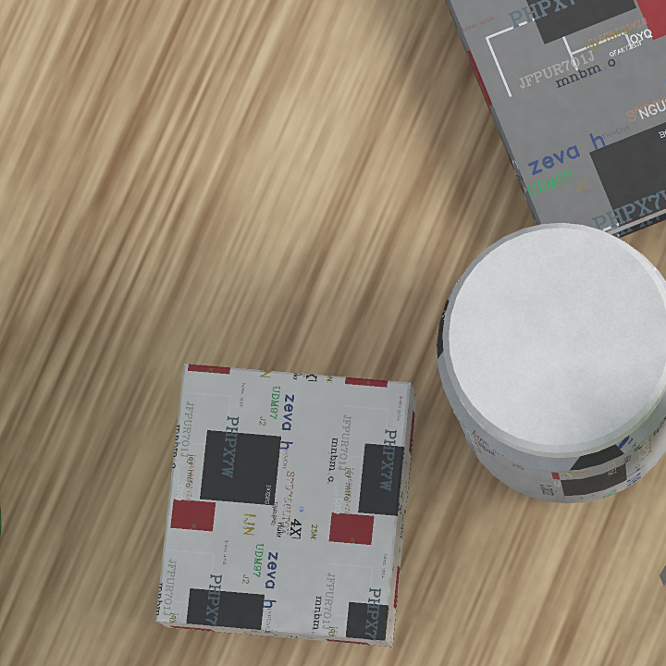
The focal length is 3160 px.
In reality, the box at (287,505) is 7.5 cm wide.
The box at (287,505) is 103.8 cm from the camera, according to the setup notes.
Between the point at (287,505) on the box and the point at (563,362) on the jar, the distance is 12.9 cm.
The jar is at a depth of 96 cm.
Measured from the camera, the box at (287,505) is 103.8 cm away.
